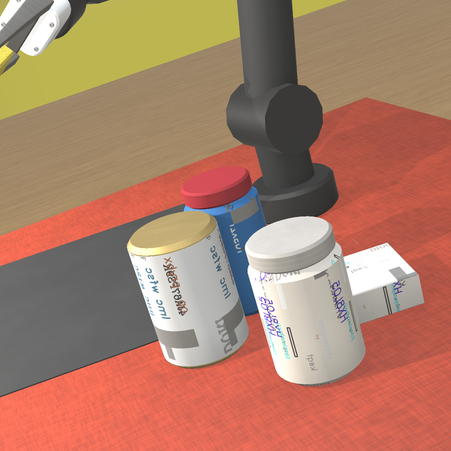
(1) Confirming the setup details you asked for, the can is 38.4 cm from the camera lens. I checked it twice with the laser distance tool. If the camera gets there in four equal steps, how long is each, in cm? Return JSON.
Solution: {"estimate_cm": 9.6}
